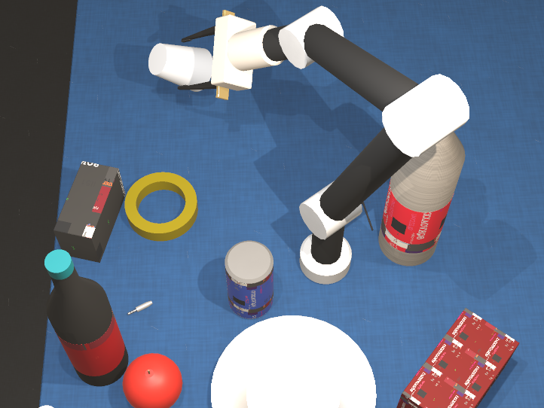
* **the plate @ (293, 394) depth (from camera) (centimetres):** 123
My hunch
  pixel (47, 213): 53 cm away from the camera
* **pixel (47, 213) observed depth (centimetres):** 216
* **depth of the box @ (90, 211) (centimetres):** 130
